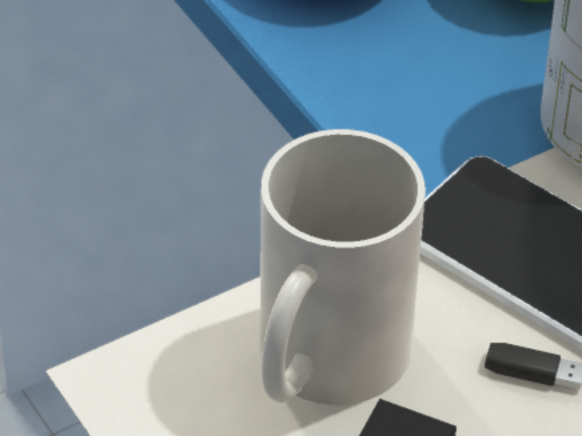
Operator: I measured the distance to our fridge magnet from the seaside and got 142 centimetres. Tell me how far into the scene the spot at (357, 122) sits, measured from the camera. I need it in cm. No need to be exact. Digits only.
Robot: 117
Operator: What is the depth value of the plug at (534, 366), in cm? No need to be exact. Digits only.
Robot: 106
